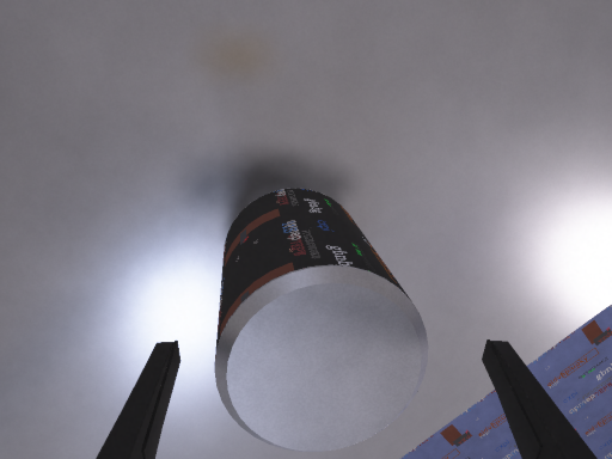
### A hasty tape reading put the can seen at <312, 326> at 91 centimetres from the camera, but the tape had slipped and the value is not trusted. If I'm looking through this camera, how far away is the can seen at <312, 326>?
The depth of the can seen at <312, 326> is 15.6 centimetres.

